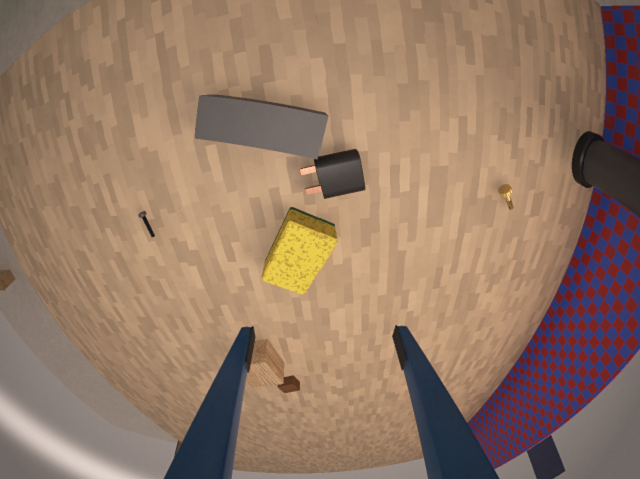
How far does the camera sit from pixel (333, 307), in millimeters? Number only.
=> 385
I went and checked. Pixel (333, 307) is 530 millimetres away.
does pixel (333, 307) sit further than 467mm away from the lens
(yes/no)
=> yes
